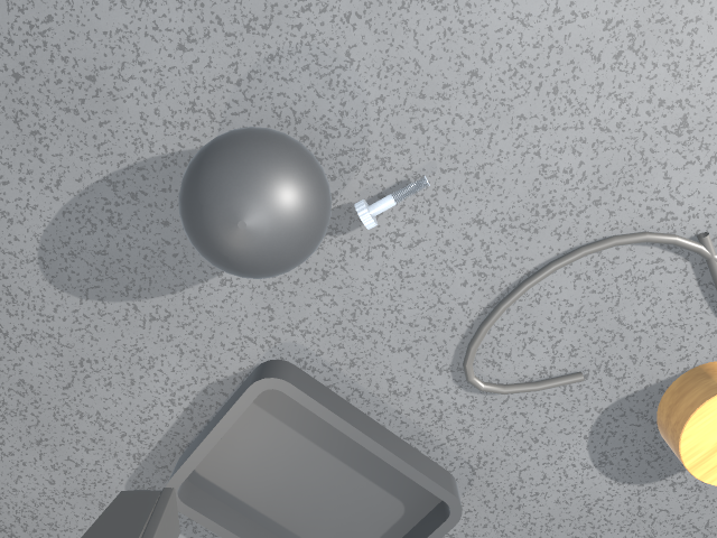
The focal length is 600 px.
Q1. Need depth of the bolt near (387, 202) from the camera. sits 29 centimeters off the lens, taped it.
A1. It's 29 centimeters.

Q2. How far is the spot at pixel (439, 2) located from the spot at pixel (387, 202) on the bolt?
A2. Straight line: 9.2 centimeters.

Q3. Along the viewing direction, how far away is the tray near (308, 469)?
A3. 35.4 centimeters from the camera.

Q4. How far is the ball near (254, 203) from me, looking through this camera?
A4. It's 23.4 centimeters away.

